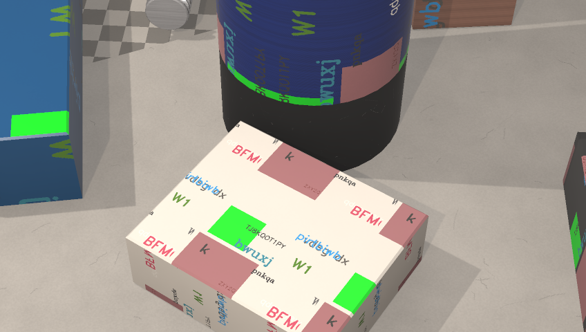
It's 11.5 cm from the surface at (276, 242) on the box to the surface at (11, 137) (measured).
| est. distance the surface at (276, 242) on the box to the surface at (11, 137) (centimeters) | 11.5 |
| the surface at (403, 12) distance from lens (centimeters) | 42.5 |
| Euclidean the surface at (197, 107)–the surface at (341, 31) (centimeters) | 11.1 |
